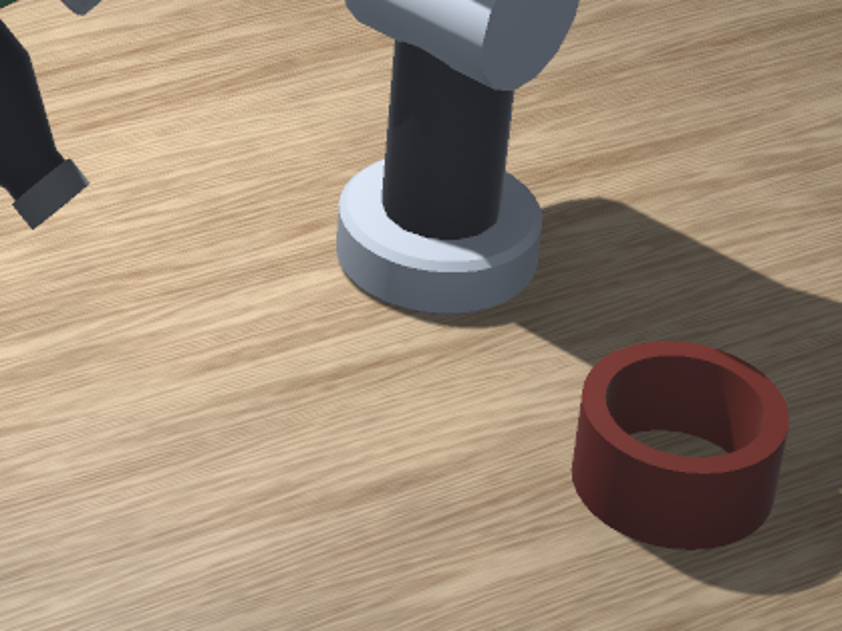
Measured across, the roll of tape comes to 0.1 m.
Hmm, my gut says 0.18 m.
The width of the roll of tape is 0.1 m.
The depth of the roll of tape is 1.39 m.
